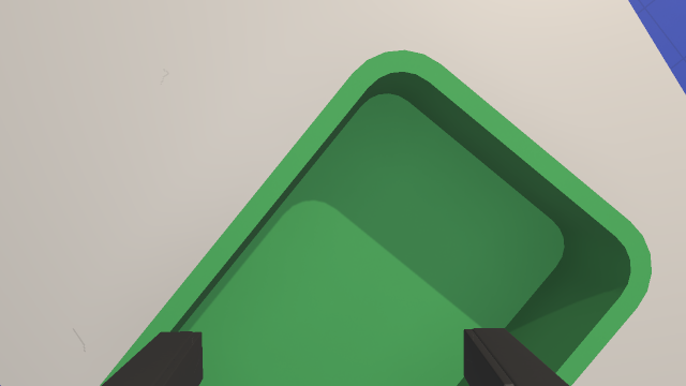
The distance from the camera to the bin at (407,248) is 28 cm.
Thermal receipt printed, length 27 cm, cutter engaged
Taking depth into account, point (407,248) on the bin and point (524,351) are 15 cm apart.
